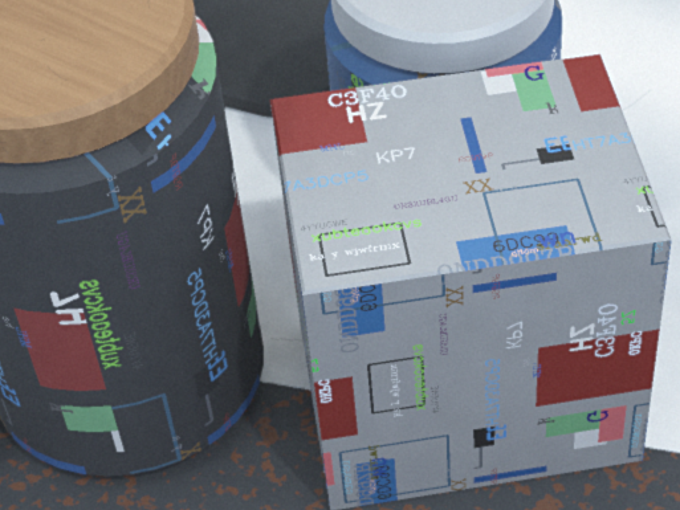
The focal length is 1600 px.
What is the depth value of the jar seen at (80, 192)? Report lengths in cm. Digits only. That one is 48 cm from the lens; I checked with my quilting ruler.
48

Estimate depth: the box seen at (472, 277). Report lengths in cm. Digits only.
49

